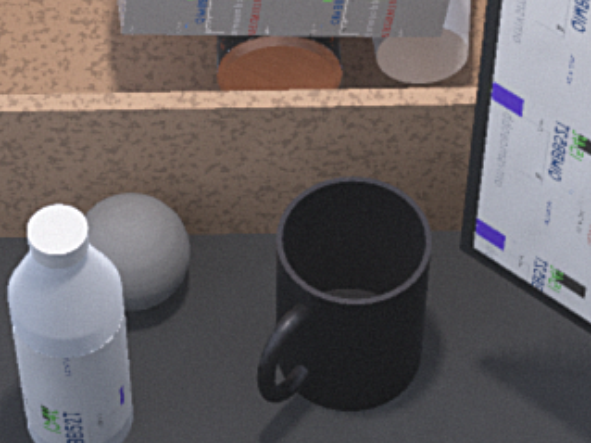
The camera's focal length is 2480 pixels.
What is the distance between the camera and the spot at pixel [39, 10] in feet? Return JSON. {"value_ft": 5.1}
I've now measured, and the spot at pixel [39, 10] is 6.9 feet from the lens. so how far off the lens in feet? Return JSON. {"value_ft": 6.9}
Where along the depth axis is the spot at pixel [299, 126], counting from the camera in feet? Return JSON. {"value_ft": 6.1}
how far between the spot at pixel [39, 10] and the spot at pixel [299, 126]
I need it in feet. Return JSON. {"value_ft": 1.1}
